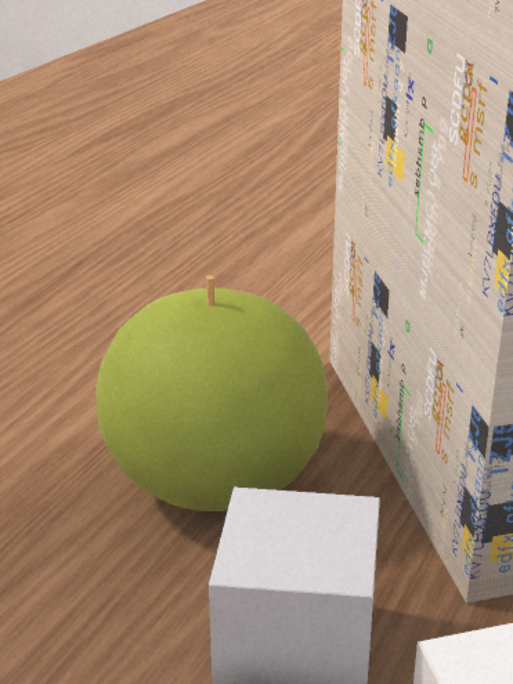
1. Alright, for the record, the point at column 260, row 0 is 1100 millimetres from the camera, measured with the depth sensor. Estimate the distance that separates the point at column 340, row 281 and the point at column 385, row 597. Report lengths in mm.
149 millimetres
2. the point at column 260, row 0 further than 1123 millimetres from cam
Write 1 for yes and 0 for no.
0
